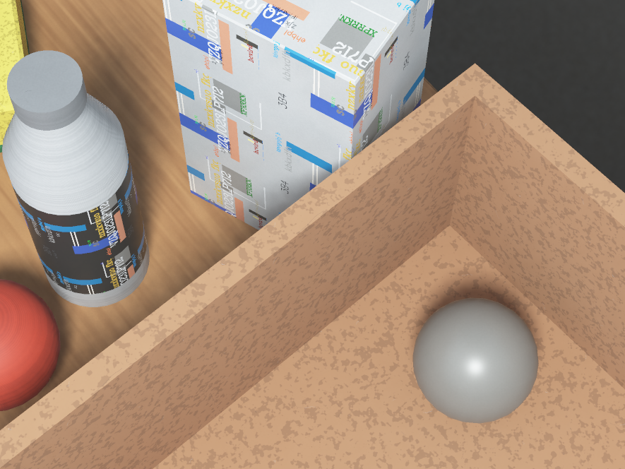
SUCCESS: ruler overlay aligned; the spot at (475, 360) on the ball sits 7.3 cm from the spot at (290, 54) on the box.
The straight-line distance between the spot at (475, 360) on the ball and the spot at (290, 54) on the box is 7.3 cm.
